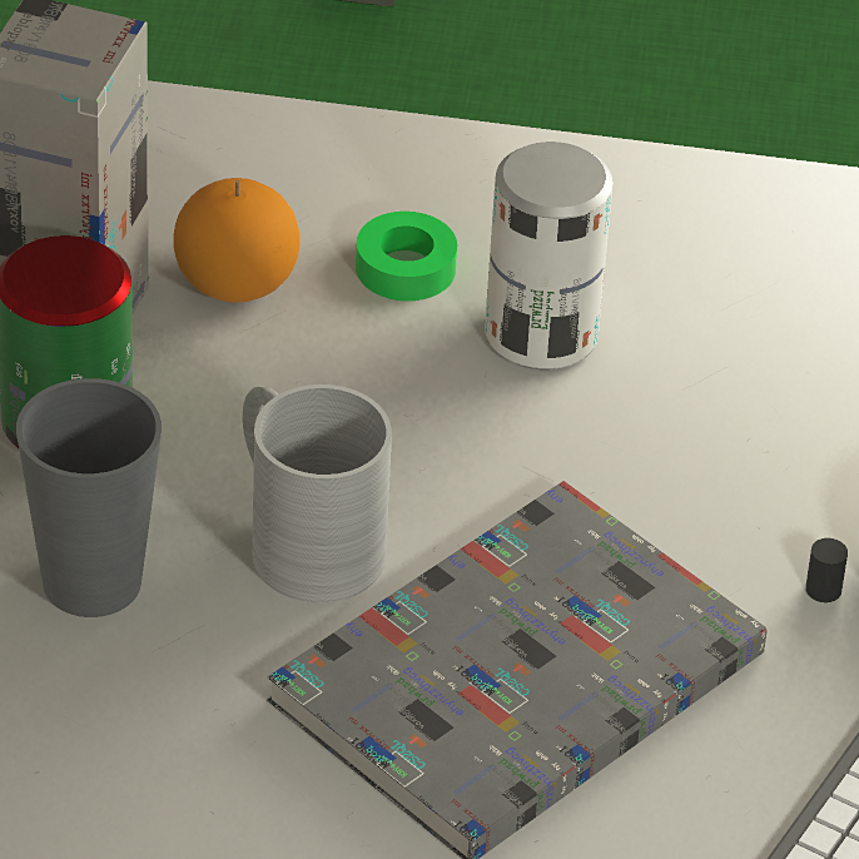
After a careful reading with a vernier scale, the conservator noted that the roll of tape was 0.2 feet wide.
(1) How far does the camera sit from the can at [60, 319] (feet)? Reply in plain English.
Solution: The camera is 7.2 feet from the can at [60, 319].
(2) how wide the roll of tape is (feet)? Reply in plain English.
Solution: 0.2 feet, going by the figure you gave.
